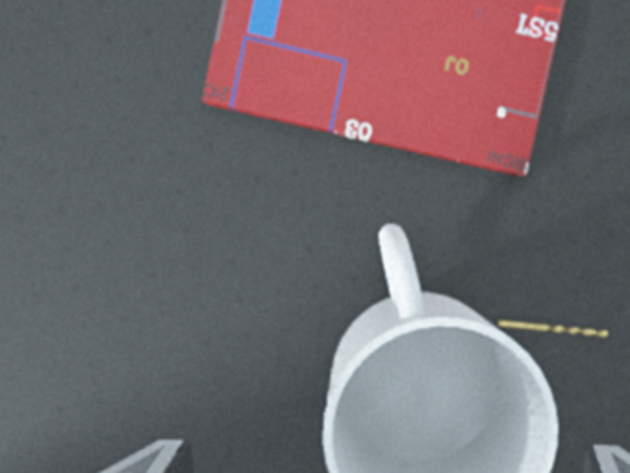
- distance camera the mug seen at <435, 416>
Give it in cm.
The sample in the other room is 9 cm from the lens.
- 39.1 cm
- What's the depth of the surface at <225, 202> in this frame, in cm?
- 39.9 cm
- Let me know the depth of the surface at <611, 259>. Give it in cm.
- 38.9 cm
